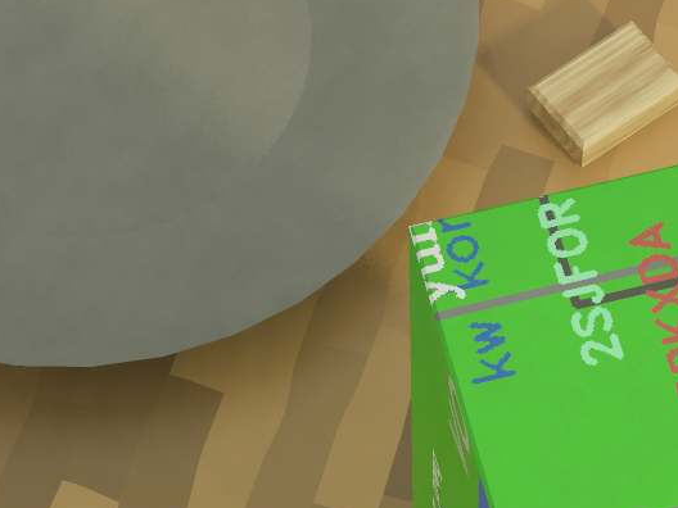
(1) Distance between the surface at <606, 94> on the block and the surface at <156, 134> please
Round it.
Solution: Roughly 12 cm
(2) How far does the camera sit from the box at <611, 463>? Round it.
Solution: Roughly 59 cm
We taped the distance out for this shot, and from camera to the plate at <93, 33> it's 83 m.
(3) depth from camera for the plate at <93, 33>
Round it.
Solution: 83 m can't be right. It looks like about 83 cm.
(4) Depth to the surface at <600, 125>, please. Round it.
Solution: Roughly 80 cm
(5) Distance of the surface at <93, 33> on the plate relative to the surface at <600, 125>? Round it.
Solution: Roughly 14 cm
